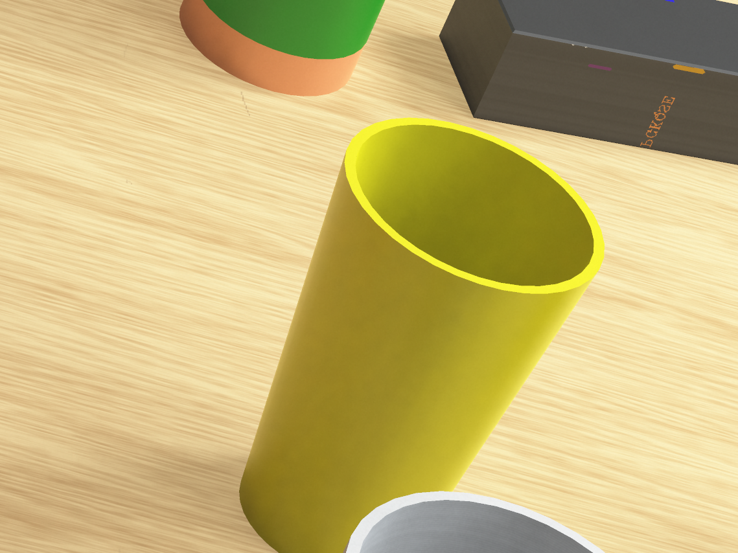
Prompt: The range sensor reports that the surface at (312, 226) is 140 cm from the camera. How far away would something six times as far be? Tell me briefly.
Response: That would be 840 cm.

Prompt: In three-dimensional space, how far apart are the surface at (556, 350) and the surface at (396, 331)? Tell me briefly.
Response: Straight line: 24.3 cm.

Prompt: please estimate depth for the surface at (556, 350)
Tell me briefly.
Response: The camera is 139.4 cm from the surface at (556, 350).

